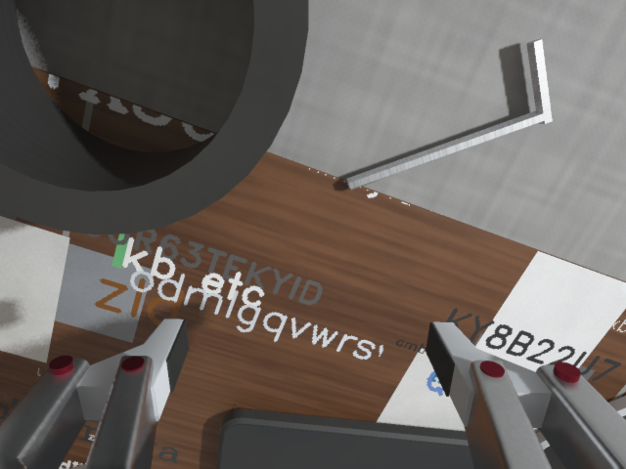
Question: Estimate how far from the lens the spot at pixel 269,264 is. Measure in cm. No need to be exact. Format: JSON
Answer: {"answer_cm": 16}

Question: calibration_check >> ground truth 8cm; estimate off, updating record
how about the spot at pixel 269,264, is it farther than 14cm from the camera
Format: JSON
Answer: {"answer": false}

